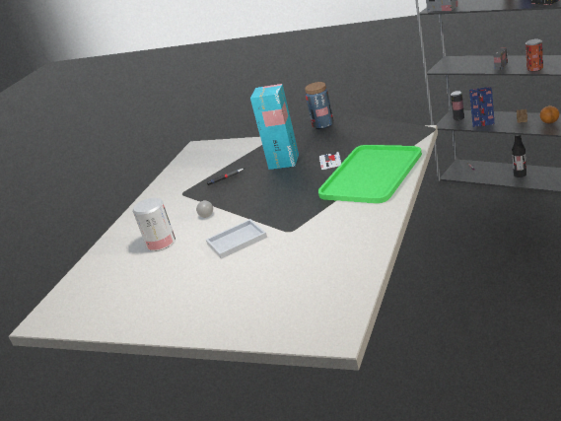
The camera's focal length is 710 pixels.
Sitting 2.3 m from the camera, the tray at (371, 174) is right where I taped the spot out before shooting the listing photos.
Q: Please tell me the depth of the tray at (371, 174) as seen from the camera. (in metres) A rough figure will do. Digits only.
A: 2.3
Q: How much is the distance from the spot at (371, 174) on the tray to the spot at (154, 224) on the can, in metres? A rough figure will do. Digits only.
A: 0.7
